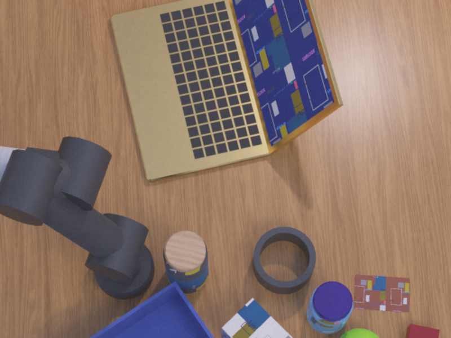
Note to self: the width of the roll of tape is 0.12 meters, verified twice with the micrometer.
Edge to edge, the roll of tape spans 0.12 meters.
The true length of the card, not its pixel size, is 0.11 meters.
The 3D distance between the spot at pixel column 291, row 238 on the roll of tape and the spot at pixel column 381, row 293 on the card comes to 0.21 meters.
